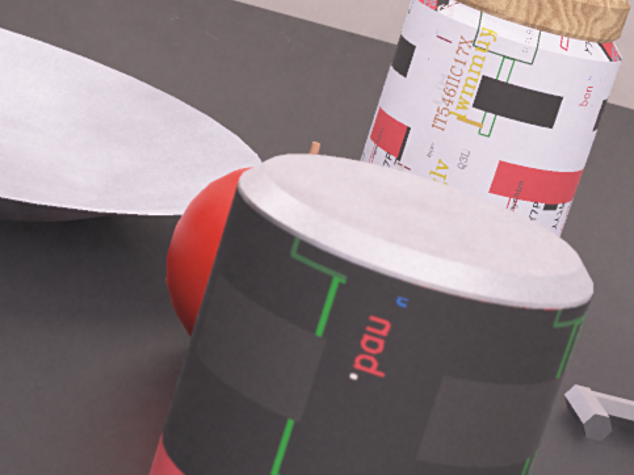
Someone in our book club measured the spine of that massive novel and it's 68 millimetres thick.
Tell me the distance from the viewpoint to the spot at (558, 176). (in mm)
834 millimetres

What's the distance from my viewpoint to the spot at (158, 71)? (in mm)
1096 millimetres

